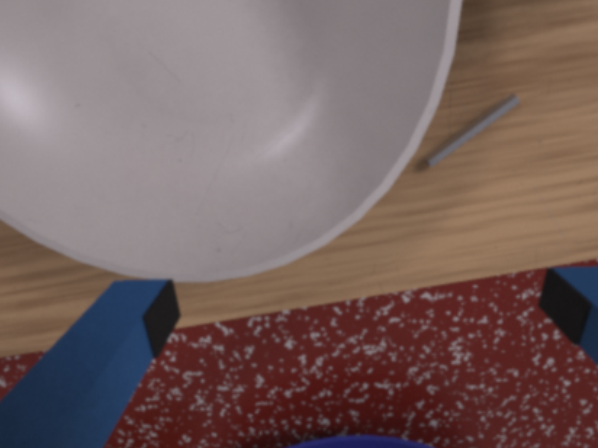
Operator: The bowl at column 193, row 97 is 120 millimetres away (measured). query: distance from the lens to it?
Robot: 120 millimetres.
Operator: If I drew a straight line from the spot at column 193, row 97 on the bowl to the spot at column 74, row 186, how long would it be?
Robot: Approx. 44 millimetres.
